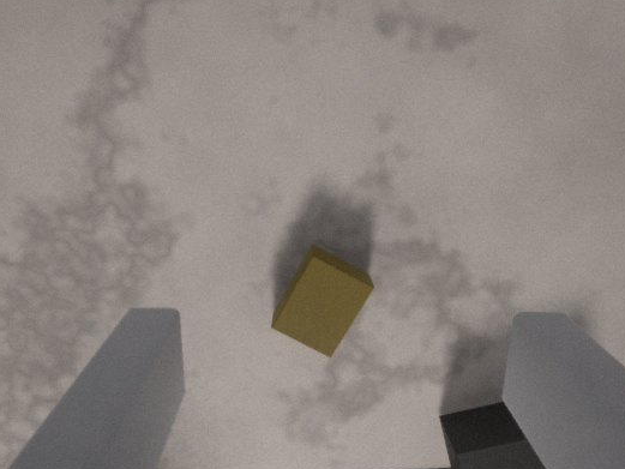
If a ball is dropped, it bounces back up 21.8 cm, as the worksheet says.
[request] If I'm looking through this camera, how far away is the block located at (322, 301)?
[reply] ~16.4 cm.
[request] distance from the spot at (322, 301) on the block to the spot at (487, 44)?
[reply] ~9.9 cm.
